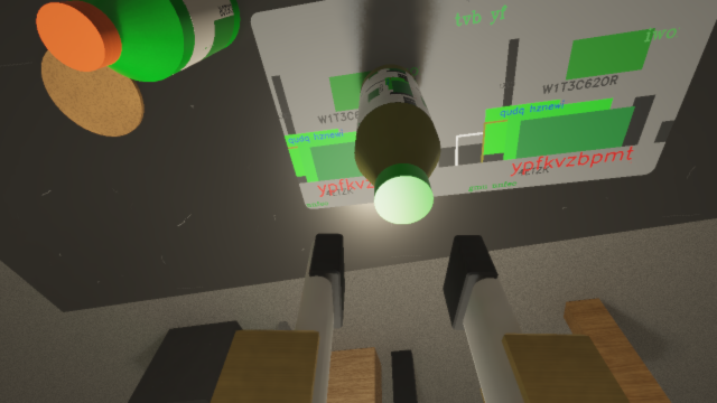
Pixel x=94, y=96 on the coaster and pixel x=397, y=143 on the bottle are 320 mm apart.
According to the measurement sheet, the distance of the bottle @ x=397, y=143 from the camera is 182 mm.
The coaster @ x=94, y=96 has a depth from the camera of 320 mm.
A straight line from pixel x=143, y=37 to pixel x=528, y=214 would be 396 mm long.
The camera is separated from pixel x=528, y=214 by 388 mm.
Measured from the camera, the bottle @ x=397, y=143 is 182 mm away.
